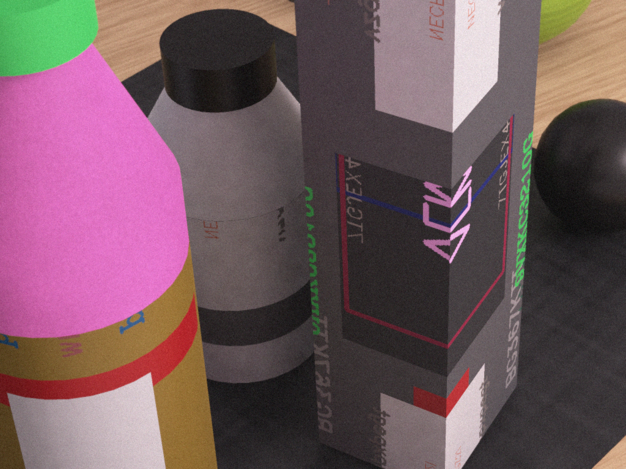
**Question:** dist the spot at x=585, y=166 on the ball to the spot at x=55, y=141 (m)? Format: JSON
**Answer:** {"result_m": 0.212}

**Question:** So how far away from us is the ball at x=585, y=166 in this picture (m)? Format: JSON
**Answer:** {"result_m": 0.45}

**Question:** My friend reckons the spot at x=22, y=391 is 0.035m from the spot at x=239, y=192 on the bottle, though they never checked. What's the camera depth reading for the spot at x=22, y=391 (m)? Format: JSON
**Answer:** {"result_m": 0.313}

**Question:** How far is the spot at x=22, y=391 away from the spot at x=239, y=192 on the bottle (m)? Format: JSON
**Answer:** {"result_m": 0.096}

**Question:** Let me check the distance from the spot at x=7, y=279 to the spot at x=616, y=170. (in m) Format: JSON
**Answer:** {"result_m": 0.22}

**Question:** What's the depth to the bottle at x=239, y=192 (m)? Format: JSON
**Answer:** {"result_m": 0.388}

